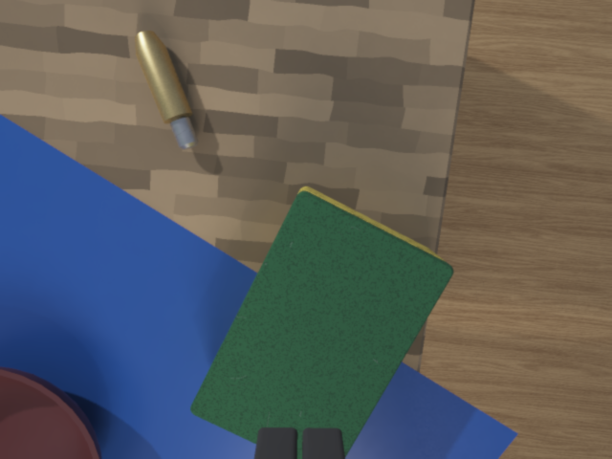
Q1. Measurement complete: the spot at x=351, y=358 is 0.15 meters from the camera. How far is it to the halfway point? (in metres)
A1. 0.075 metres

